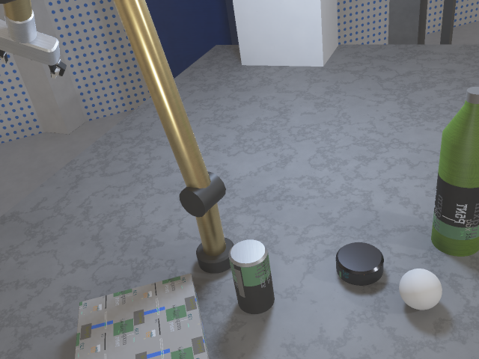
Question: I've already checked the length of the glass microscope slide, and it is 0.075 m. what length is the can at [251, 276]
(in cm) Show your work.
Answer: Depth: about 81.5 cm
Opposite edges: (245, 240), (260, 313)
Span in pixels = sqrt((260 - 245)^2 + (313 - 240)^2) = 75 px
Focal length: about 480 px
Physical span = depth * span in pixels / focal length = 81.5 * 75 / 480 = 12.7 cm
